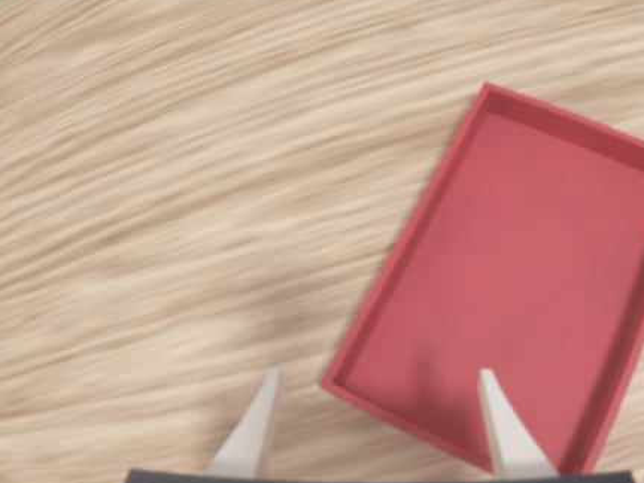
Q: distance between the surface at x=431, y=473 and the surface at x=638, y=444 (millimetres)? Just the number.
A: 86
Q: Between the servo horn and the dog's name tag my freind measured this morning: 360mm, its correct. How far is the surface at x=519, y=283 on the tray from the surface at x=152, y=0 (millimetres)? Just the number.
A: 320
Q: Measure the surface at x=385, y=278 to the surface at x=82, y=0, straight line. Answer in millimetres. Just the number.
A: 355
